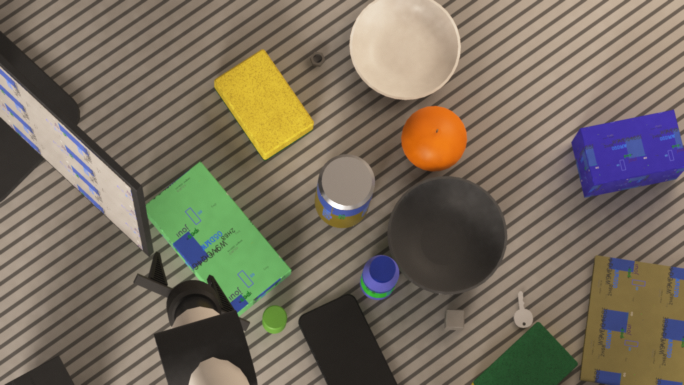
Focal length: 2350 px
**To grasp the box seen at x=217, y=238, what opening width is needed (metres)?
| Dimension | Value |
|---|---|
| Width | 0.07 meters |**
It's 0.07 meters.

